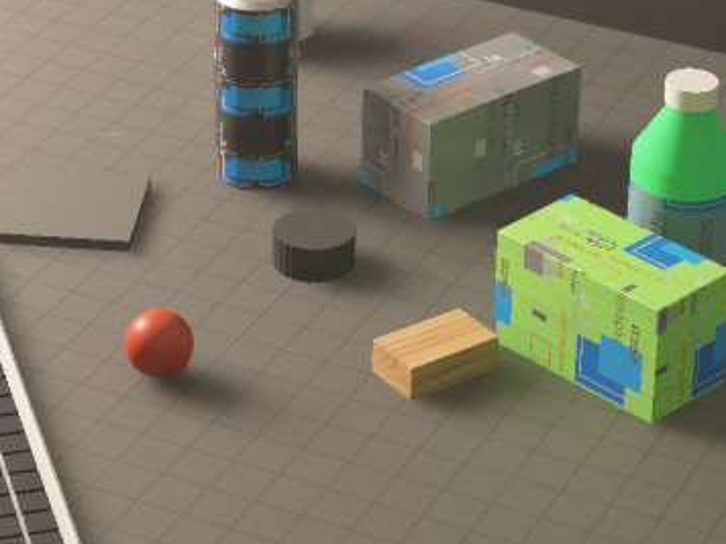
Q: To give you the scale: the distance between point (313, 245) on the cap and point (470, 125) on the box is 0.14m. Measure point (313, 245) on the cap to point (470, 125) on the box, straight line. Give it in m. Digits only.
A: 0.14
